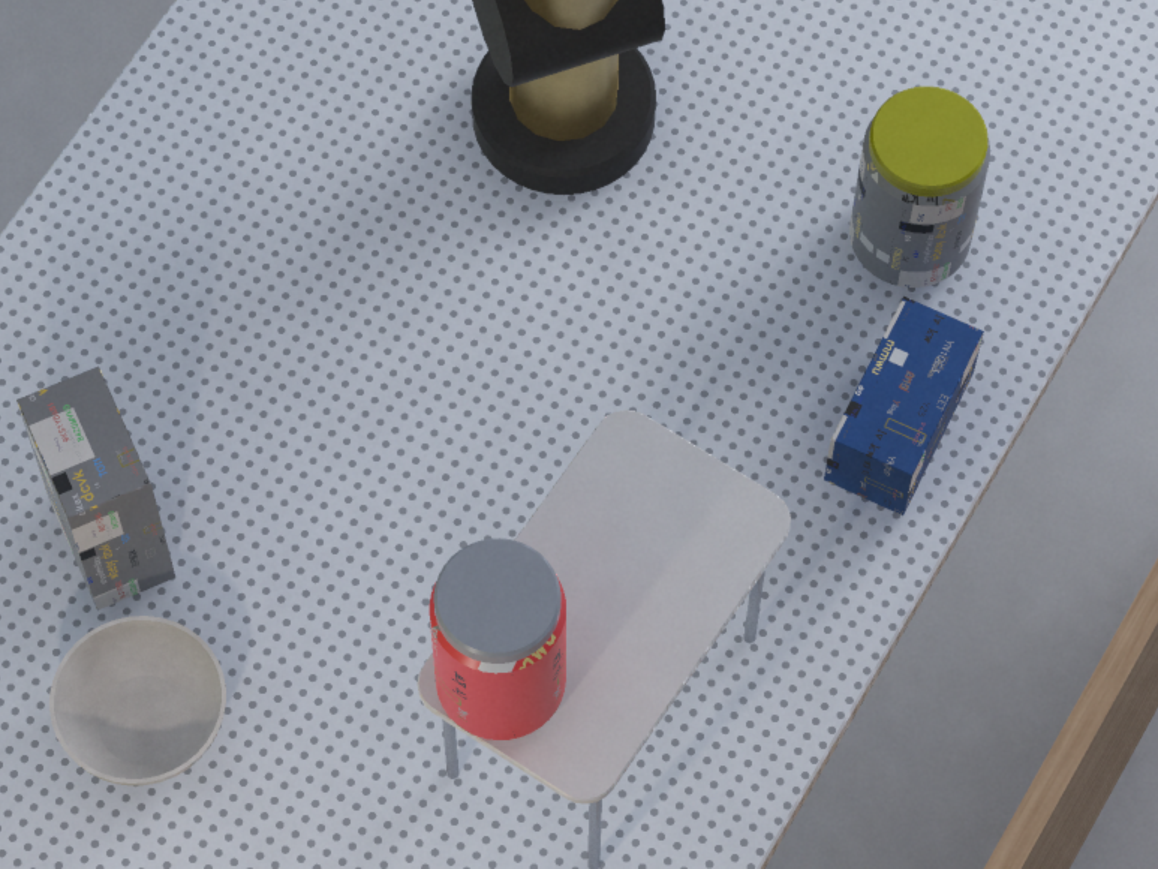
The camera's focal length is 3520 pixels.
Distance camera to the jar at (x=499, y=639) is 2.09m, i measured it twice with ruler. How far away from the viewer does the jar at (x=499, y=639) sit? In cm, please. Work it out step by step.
Depth ≈ 209.0 cm (from the question)
So the depth is 209.0 cm.
